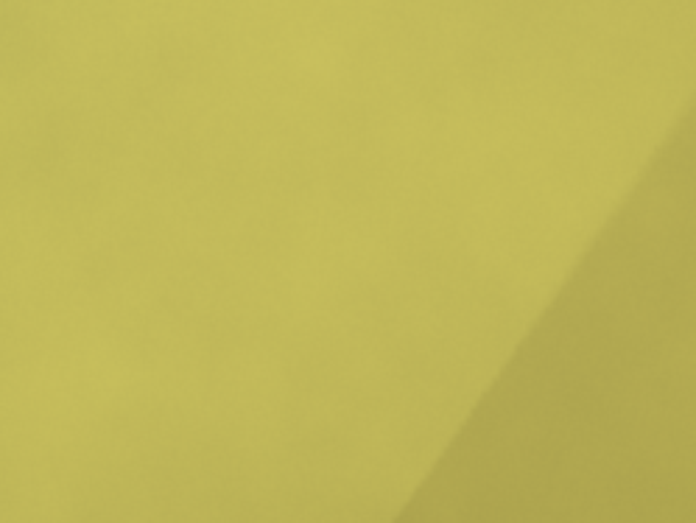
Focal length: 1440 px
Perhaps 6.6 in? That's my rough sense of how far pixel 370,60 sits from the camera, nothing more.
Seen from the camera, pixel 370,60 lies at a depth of 9.3 in.
